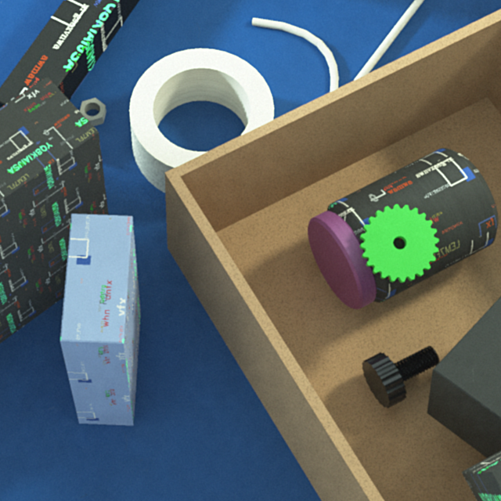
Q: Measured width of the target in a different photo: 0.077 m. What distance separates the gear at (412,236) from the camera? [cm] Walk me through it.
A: True span ≈ 5.0 cm
Edge pixels: (372, 266), (425, 220)
Span in pixels = √((425 - 372)² + (266 - 220)²) = 70 px
Focal length ≈ 1370 px
Distance from the camera = focal length × true span / span in pixels = 1370 × 5.0 / 70 = 97.9 cm
